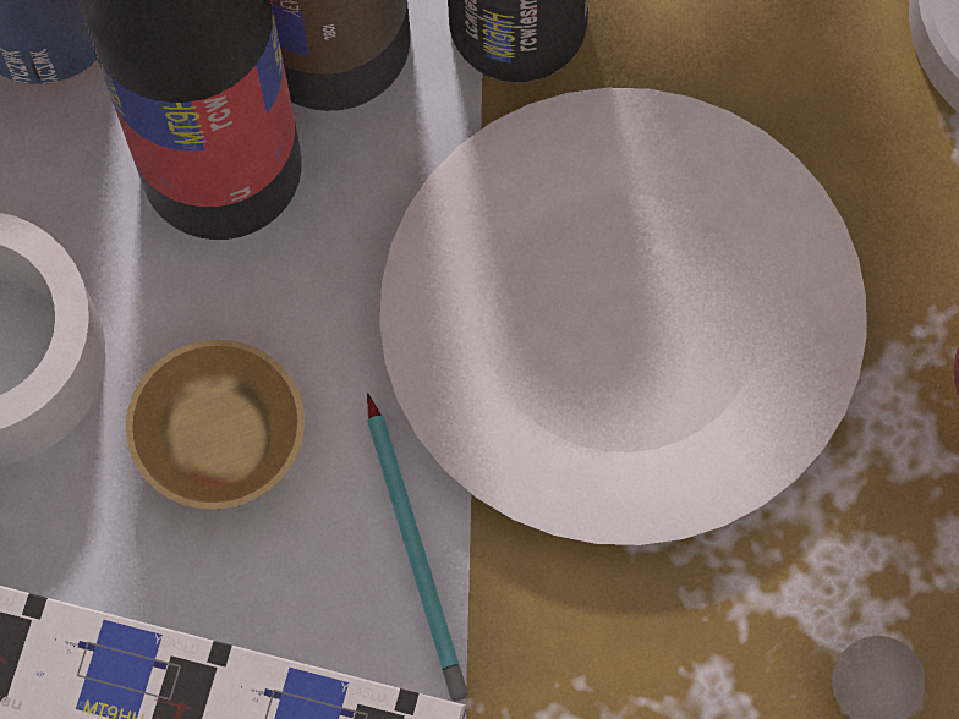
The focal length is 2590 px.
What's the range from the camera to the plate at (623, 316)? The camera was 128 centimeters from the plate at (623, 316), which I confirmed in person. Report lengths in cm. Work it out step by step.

Depth ≈ 128.0 cm (your figure)
So the depth is 128.0 cm.
